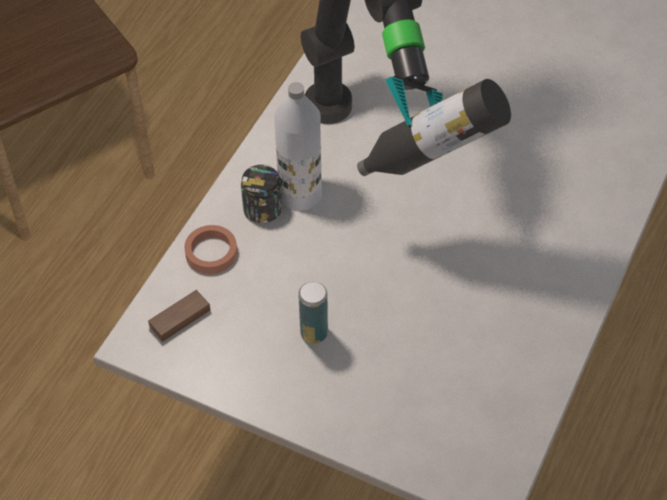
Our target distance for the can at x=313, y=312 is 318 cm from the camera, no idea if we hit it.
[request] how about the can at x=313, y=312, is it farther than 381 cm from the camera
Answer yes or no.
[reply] no
